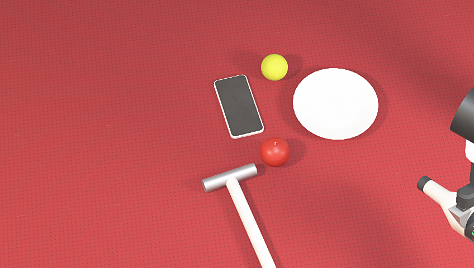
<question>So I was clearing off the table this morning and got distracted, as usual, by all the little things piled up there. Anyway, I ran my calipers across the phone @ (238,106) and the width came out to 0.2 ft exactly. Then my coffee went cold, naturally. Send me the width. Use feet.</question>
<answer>0.2 ft.</answer>
